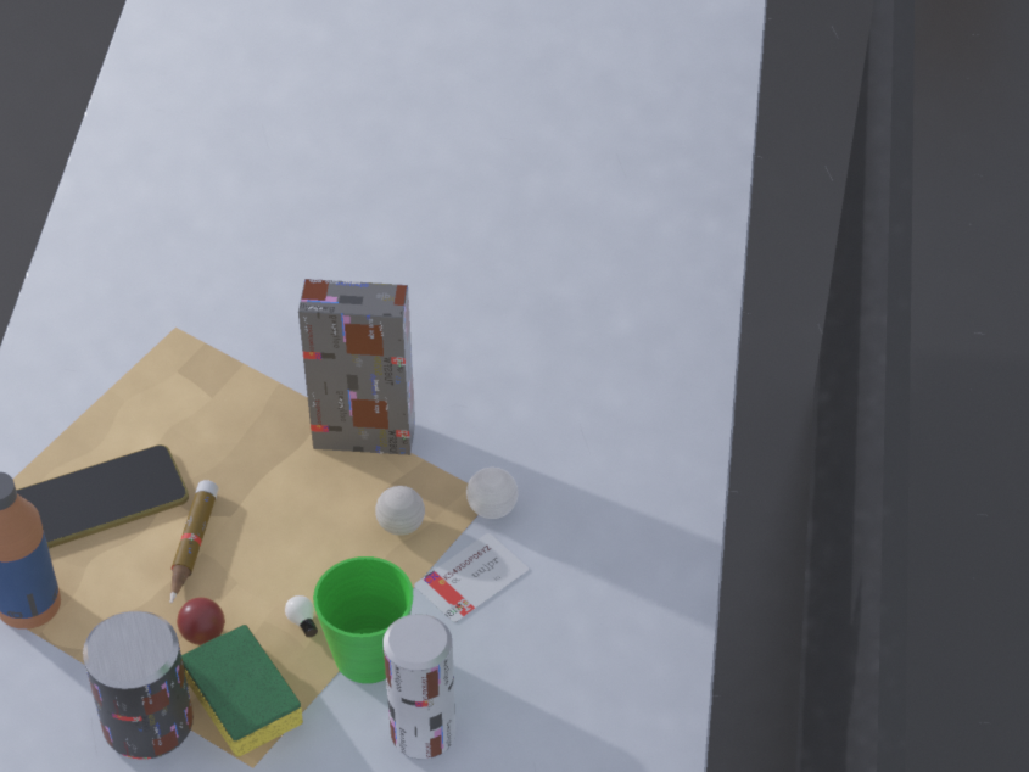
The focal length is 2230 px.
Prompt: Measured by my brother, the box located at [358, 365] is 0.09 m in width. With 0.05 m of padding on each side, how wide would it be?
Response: 0.19 m

